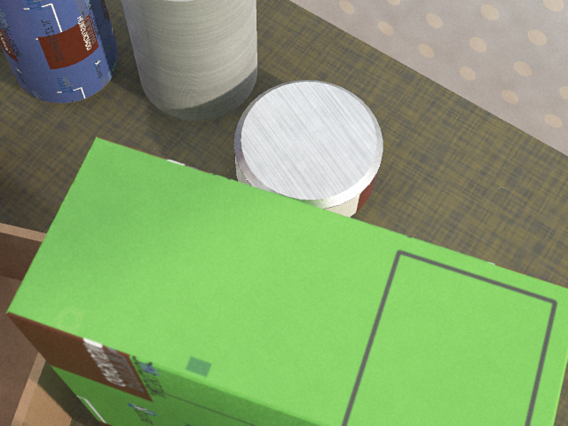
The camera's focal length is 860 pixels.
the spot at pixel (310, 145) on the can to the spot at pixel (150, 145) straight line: 0.104 m.
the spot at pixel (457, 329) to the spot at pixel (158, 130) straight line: 0.315 m.
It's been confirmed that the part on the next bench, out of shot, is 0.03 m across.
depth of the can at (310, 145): 0.486 m.
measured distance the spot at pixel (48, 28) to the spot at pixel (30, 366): 0.182 m.
